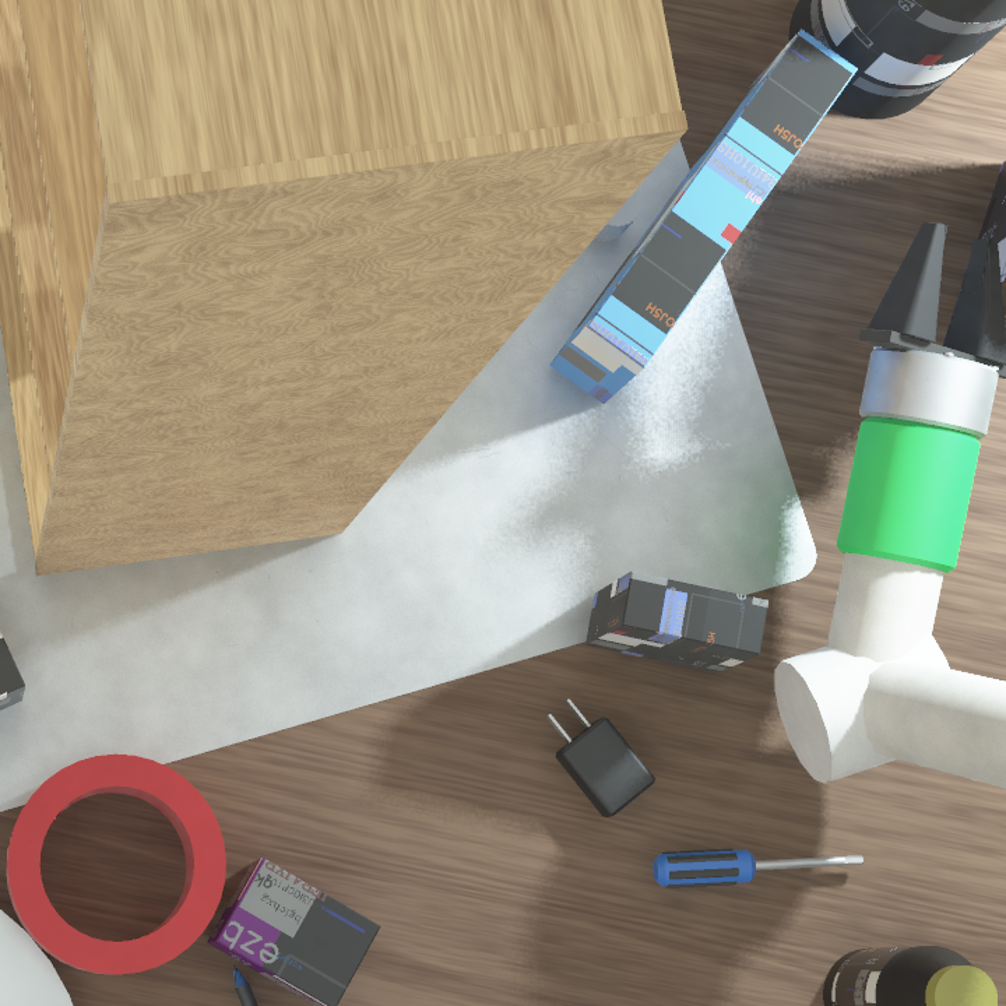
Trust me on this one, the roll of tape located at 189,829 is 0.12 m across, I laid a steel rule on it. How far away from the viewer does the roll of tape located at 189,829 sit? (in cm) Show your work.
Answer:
Physical size ≈ 12.0 cm (as stated)
Edges: (38, 943), (194, 787)
Size in the image = √((194 - 38)² + (943 - 787)²) = 221 px
Focal length ≈ 2810 px
Depth = focal length × physical size / size in the image = 2810 × 12.0 / 221 = 152.6 cm
